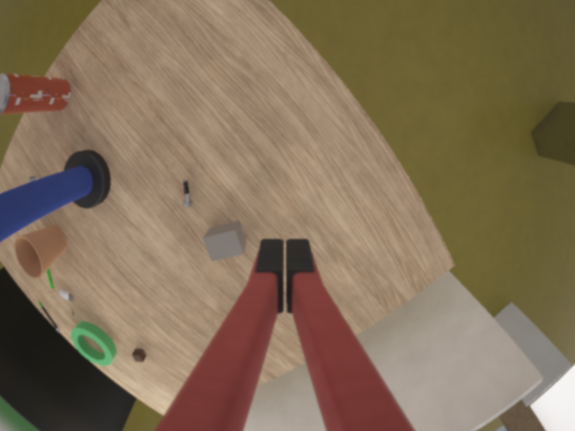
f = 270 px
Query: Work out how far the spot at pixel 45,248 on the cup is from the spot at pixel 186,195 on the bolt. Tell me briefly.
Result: It's about 26.7 cm.
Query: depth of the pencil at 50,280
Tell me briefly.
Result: Roughly 40.1 cm from the viewpoint.
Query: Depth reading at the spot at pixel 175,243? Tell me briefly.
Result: Somewhere near 38.3 cm.
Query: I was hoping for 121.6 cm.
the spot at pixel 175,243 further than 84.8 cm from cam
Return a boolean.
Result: False
